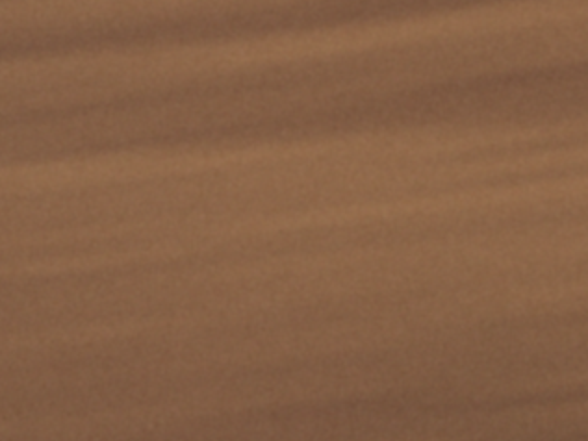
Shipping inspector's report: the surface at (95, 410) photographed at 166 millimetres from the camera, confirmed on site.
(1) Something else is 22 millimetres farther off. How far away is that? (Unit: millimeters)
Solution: 188 millimetres
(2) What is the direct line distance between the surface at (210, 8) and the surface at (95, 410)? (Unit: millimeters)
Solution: 53 millimetres
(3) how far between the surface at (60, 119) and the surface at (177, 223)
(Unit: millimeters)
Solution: 21 millimetres
